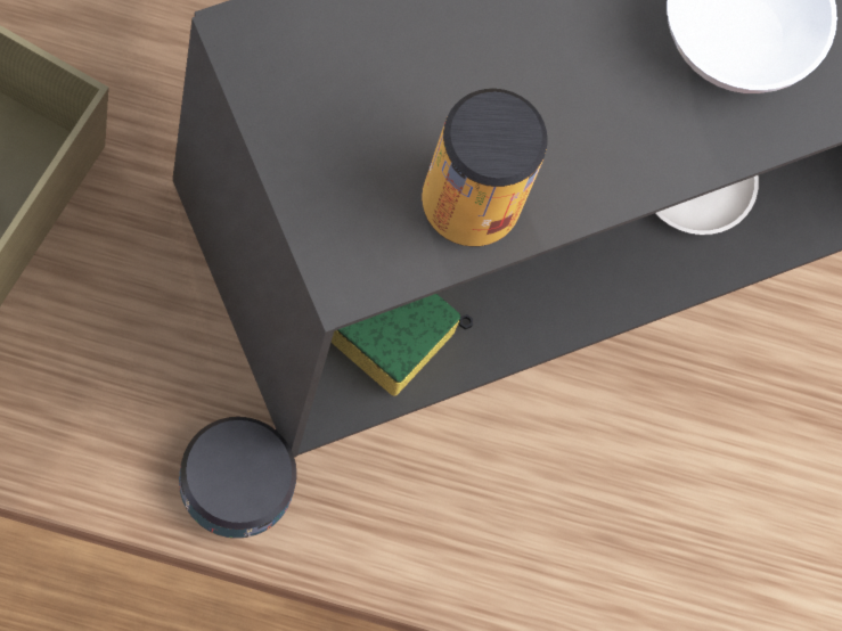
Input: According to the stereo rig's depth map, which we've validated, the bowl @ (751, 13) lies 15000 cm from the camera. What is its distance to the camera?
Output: About 213 cm, going by the photo. Is 15000 cm a typo?
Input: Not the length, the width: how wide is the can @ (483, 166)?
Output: Approximately 6 cm.
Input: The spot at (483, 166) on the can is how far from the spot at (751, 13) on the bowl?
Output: Approximately 29 cm.
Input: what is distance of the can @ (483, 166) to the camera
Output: Approximately 194 cm.
